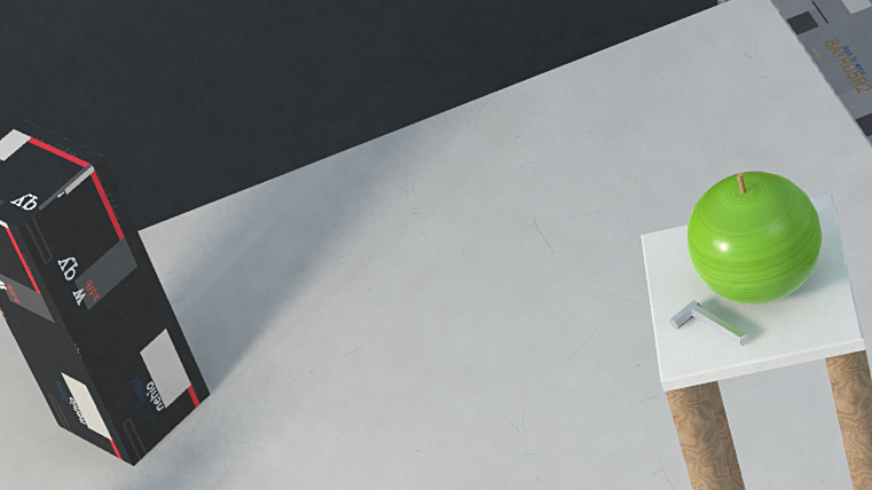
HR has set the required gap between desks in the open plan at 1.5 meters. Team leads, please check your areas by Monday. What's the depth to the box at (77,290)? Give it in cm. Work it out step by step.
True size ≈ 21.3 cm
Opposite edges: (3, 137), (158, 442)
Apparent size = sqrt((158 - 3)^2 + (442 - 137)^2) = 342 px
Focal length ≈ 2770 px
Depth = focal length * true size / apparent size = 2770 * 21.3 / 342 = 172.5 cm
